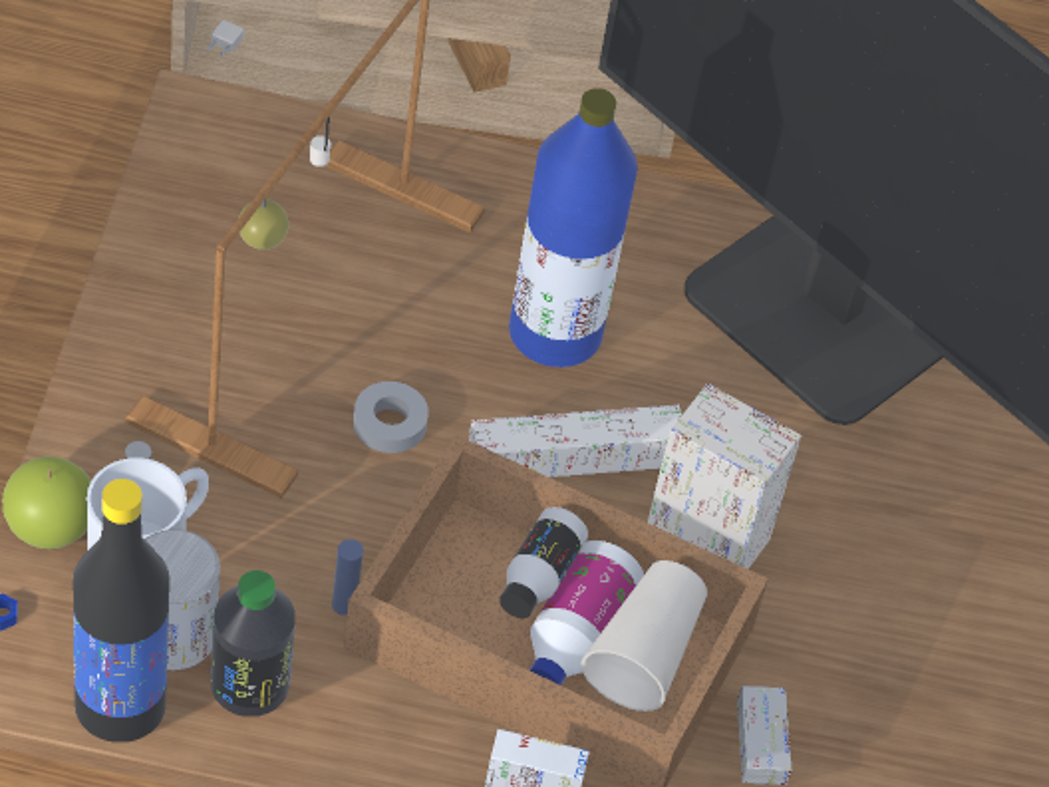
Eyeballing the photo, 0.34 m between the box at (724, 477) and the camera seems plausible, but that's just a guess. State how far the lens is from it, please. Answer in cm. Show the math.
Real size ≈ 11.3 cm
Opposite edges: (666, 448), (780, 500)
Size in the image = √((780 − 666)² + (500 − 448)²) = 125 px
Focal length ≈ 3090 px
Distance = focal length × real size / size in the image = 3090 × 11.3 / 125 = 279.3 cm
